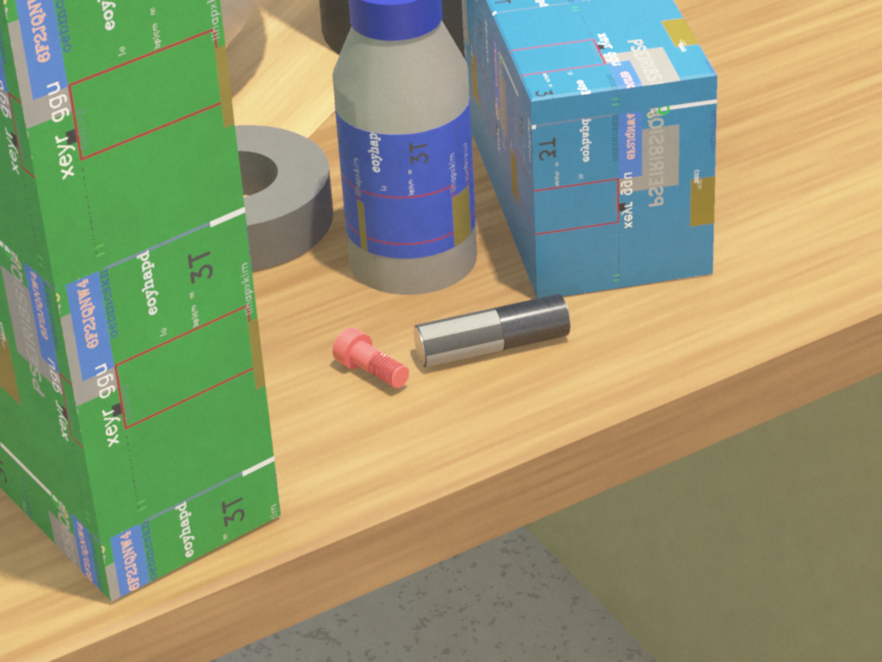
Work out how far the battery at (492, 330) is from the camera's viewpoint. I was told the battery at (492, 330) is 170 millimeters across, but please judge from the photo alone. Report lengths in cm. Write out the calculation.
Physical size ≈ 1.4 cm
Opposite edges: (487, 308), (496, 350)
Apparent size = sqrt((496 - 487)^2 + (350 - 308)^2) = 43 px
Focal length ≈ 2320 px
Depth = focal length * physical size / apparent size = 2320 * 1.4 / 43 = 75.5 cm
